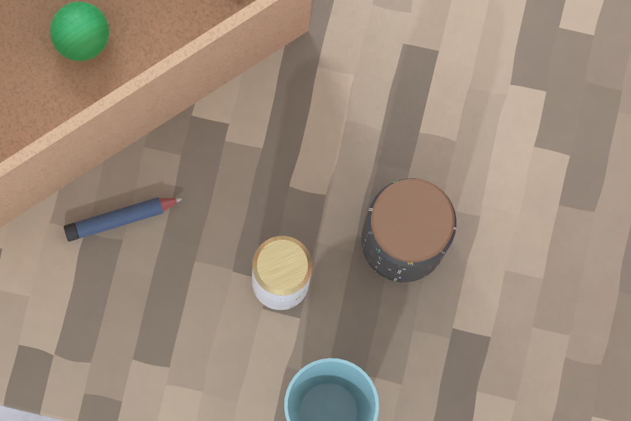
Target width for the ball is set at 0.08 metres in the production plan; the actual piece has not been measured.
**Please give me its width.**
0.05 metres

